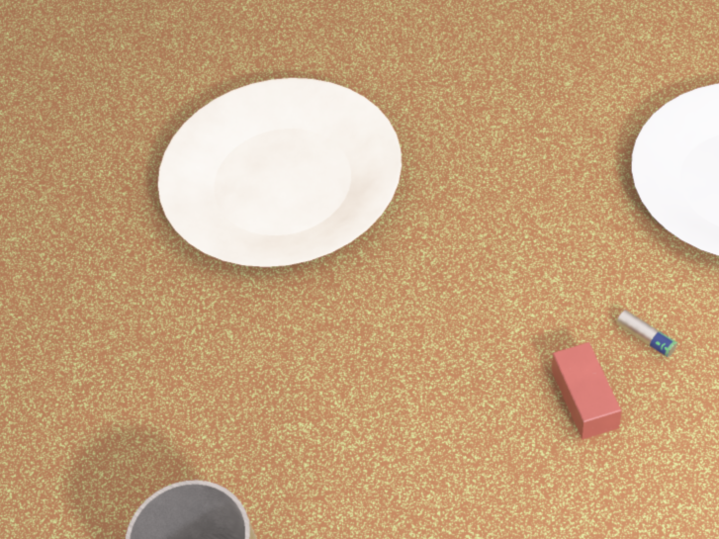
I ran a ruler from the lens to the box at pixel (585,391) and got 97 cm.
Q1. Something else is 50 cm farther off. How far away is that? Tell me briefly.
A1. It works out to 147 cm.

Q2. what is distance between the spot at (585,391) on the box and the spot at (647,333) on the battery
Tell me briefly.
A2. I get 8.2 cm.

